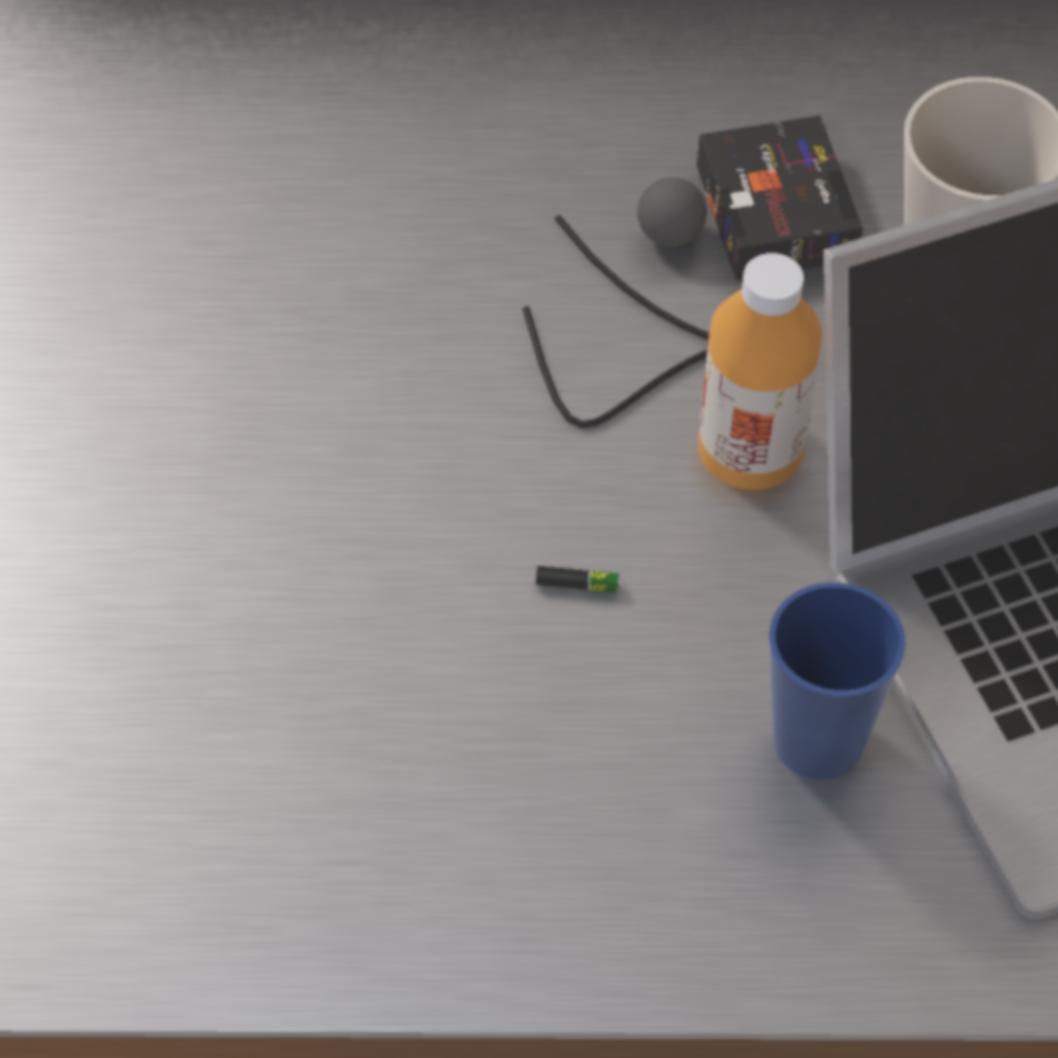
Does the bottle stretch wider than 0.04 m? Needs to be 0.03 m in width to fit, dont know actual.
Yep.
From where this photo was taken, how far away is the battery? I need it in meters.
1.66 m.
